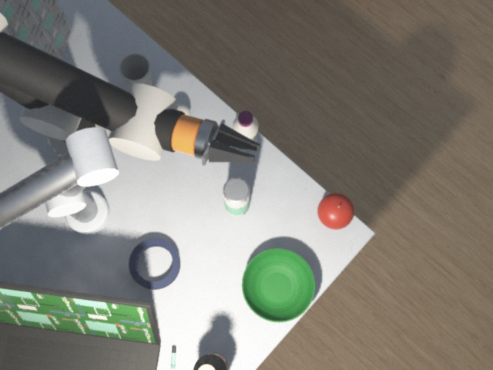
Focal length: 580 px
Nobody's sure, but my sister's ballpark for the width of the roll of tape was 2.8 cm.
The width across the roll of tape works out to 10.3 cm.
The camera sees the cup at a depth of 130.6 cm.
